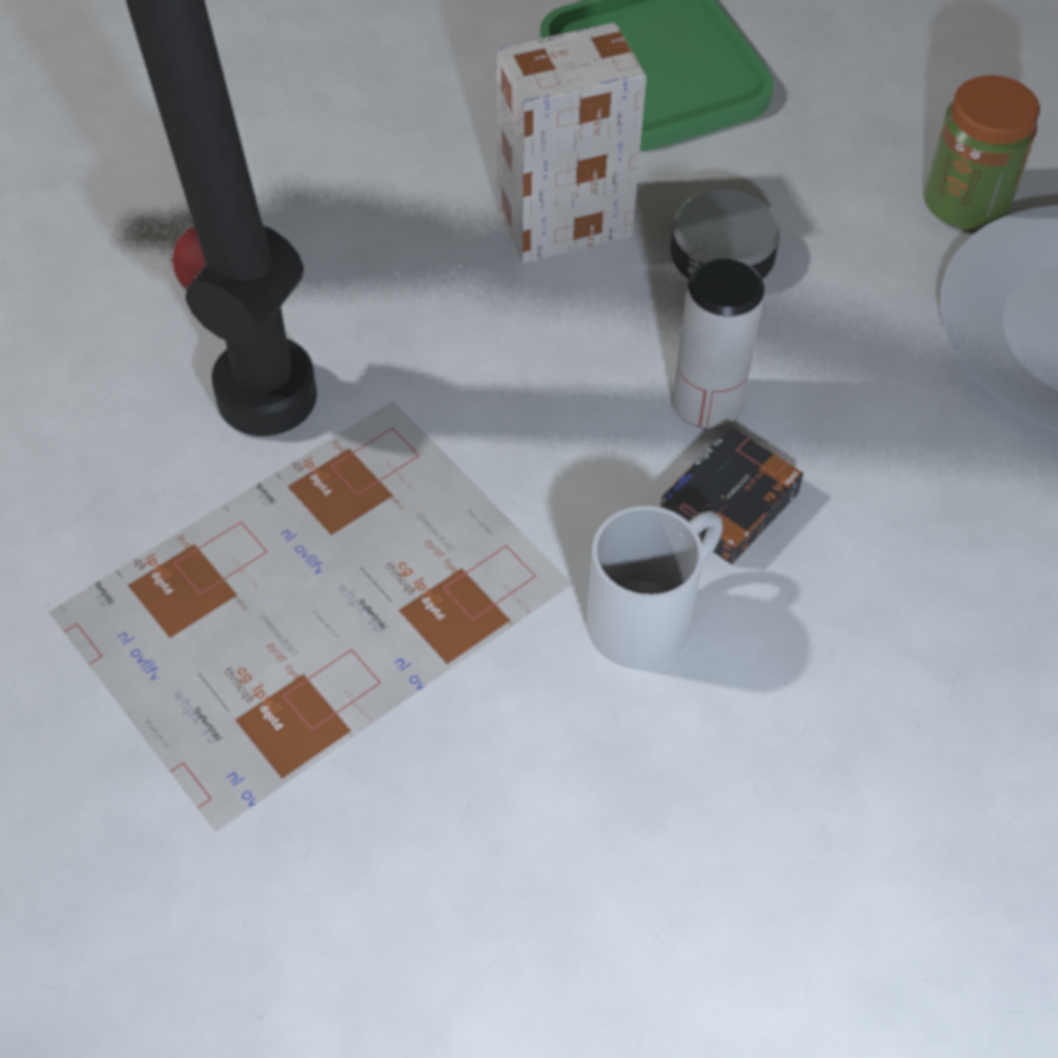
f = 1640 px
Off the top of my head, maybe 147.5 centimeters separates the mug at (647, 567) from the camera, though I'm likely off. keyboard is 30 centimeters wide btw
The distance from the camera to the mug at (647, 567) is 112.8 centimeters.
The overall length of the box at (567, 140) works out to 17.4 centimeters.
